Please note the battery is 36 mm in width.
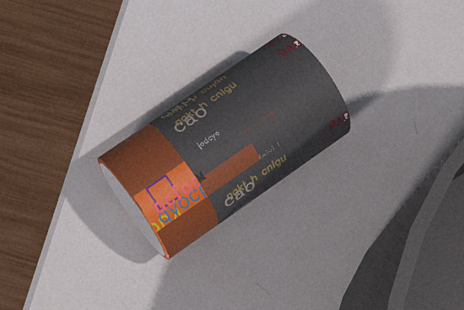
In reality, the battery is 36 mm wide.
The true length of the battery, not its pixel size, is 72 mm.
